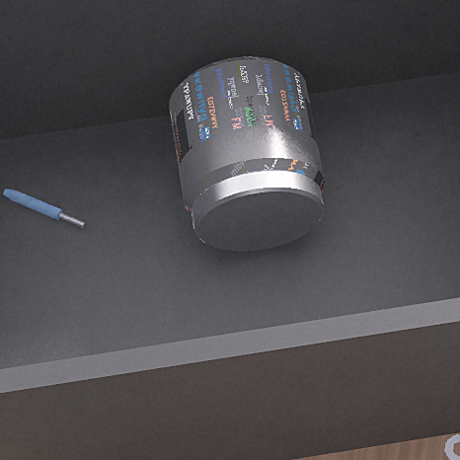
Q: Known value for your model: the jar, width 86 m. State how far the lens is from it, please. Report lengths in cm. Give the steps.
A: 86 m can't be right, so I'll go by the picture.
Physical span ≈ 8.6 cm
Endpoints: (177, 165), (315, 142)
Span in the image = sqrt((315 - 177)^2 + (165 - 142)^2) = 140 px
Focal length ≈ 1930 px
Depth = focal length * physical span / span in the image = 1930 * 8.6 / 140 = 118.6 cm
